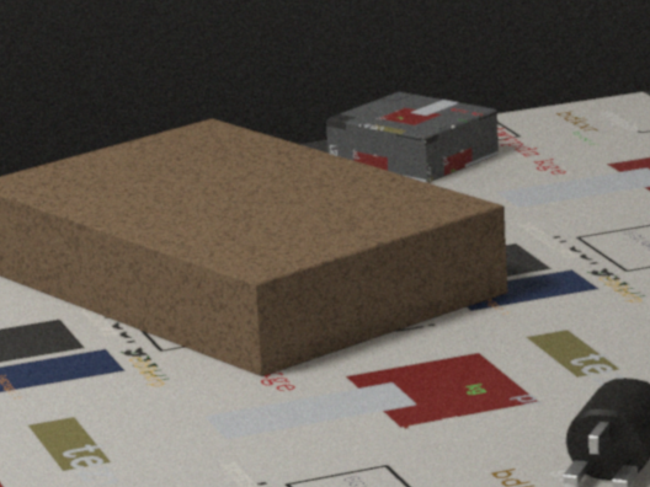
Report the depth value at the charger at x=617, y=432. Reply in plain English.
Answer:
The camera depth at the charger at x=617, y=432 is 4.5 ft.
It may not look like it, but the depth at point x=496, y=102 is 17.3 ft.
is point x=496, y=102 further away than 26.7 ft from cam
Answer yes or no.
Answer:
No.
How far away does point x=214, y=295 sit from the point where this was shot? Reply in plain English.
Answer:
The camera sees point x=214, y=295 at a depth of 5 ft.
